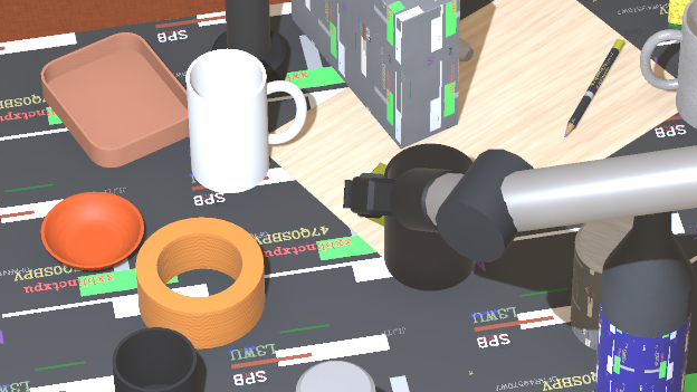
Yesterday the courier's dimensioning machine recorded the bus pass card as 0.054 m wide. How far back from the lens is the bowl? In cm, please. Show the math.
Physical span ≈ 9.2 cm
Opposite edges: (41, 231), (143, 231)
Span in pixels = 143 - 41 = 102 px
Focal length ≈ 3460 px
Depth = focal length * physical span / span in pixels = 3460 * 9.2 / 102 = 312.1 cm
